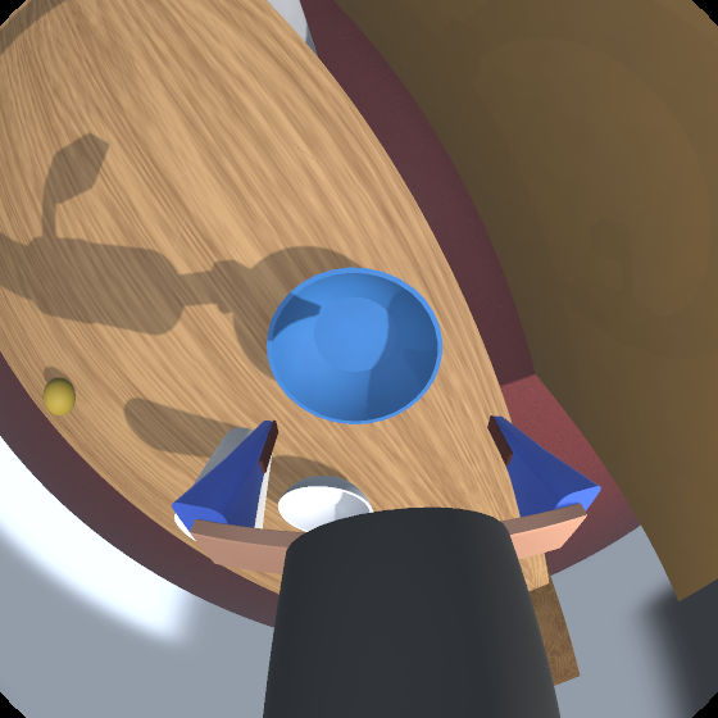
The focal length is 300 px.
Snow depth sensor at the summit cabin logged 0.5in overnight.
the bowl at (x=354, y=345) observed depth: 8.3in.
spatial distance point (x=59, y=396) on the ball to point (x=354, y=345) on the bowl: 12.4in.
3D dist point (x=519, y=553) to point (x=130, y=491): 19in.
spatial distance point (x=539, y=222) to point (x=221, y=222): 26.4in.
